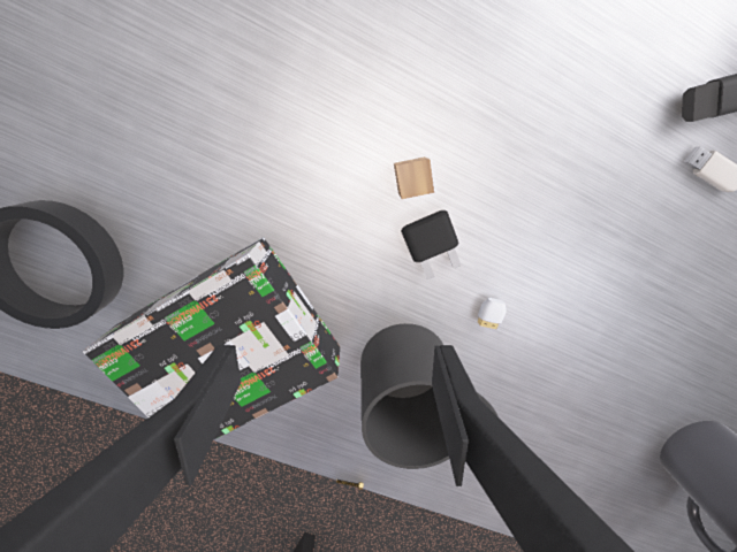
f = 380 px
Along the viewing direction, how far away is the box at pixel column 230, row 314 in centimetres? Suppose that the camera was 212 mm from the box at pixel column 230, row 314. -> 21.2 cm from the camera.
